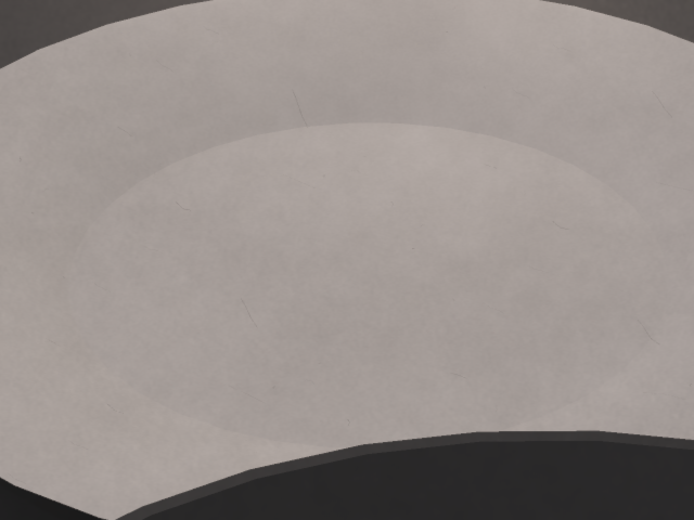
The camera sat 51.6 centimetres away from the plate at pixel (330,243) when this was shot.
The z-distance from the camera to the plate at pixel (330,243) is 51.6 centimetres.
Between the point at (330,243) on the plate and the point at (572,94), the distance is 6 centimetres.
